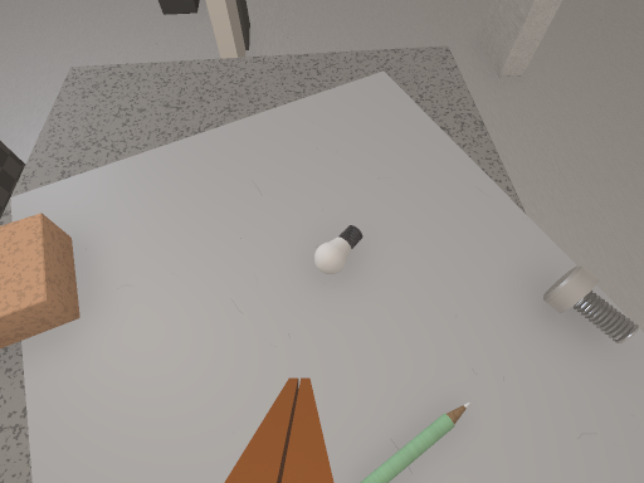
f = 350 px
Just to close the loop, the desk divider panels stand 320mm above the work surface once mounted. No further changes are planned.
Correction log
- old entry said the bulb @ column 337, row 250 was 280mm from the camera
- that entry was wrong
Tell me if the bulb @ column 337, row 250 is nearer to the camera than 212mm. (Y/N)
N

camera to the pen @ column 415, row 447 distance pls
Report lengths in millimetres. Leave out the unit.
230

